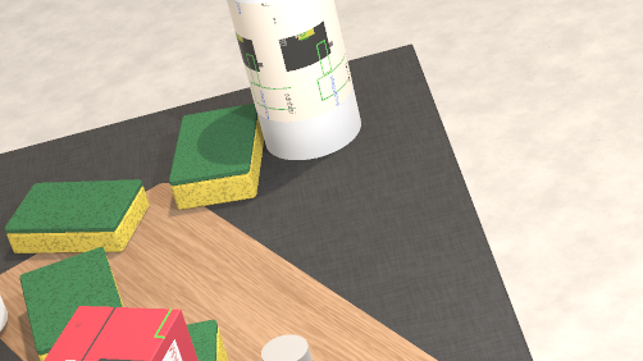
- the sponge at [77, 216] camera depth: 4.4 feet.
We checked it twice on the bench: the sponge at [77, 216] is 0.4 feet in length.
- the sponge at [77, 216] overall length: 0.4 feet.
